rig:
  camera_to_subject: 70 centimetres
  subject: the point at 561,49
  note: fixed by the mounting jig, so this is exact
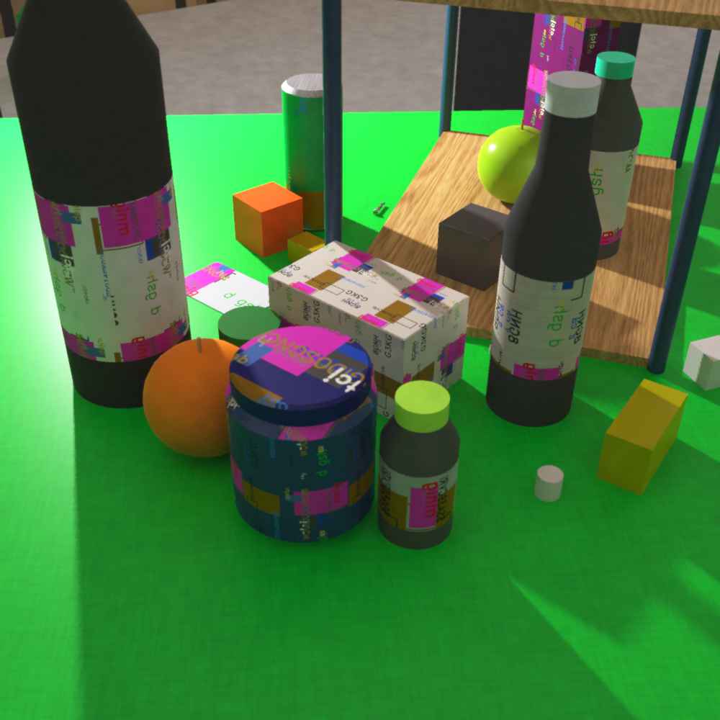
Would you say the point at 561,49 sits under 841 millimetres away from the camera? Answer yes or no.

yes

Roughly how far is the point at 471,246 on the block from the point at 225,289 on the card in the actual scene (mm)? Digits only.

164

